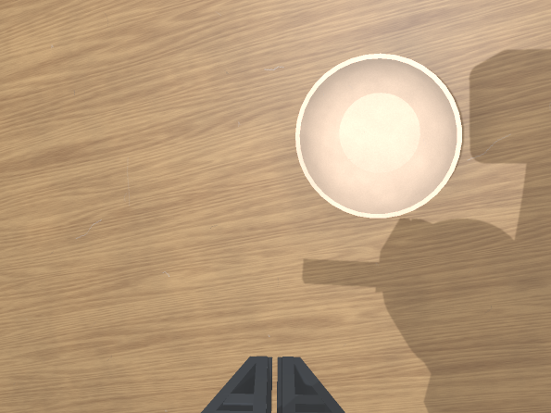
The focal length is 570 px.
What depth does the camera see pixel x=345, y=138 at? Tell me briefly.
40.5 cm or so.

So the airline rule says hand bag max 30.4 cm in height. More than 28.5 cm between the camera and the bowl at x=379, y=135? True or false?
True

